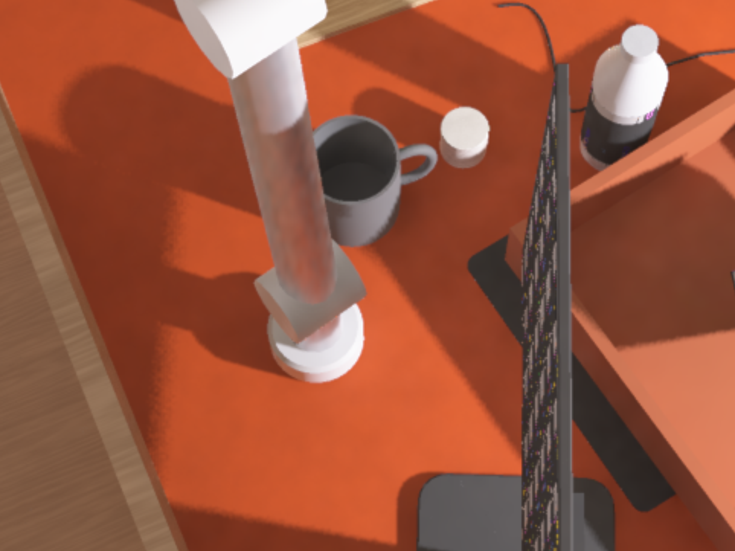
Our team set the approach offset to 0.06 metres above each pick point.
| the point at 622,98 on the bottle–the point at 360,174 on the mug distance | 0.27 metres |
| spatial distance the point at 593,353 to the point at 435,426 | 0.15 metres |
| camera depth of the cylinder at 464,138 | 1.62 metres |
